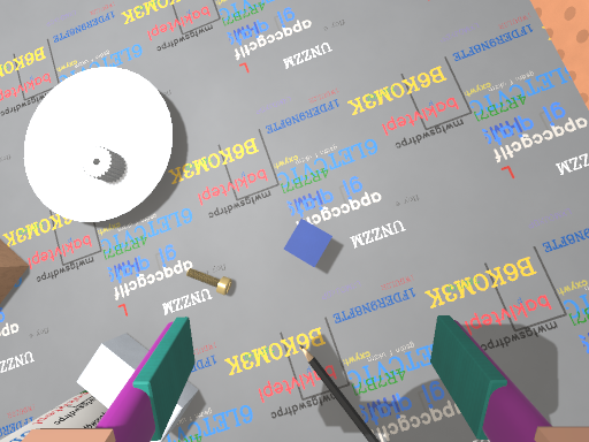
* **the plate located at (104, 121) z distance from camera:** 28 cm
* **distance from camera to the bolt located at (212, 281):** 25 cm
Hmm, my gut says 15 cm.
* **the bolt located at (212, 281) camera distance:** 25 cm
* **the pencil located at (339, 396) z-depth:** 23 cm
